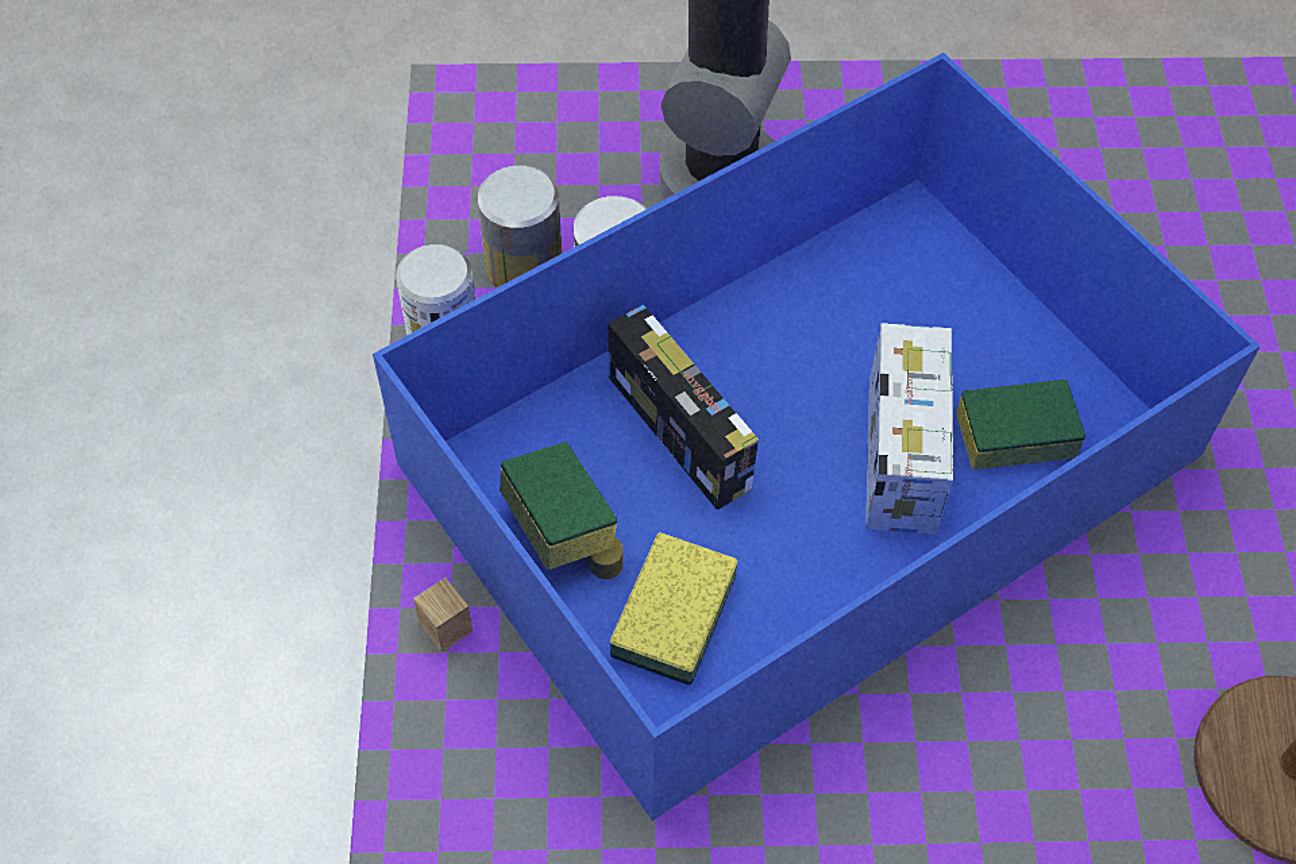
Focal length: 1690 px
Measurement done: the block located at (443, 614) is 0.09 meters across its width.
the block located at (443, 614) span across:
0.09 meters.
